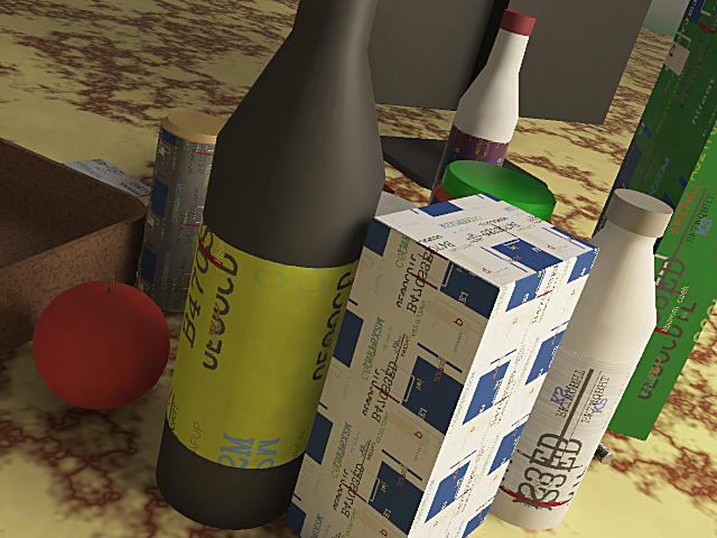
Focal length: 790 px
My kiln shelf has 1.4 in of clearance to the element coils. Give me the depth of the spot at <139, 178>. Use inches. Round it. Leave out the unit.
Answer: 30
